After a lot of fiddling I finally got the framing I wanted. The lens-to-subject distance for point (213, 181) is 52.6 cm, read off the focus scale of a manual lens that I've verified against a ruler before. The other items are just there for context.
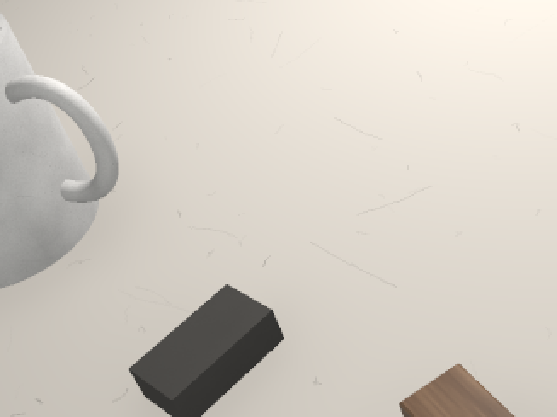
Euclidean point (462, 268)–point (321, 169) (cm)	10.7
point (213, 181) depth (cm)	52.6
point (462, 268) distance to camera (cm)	42.6
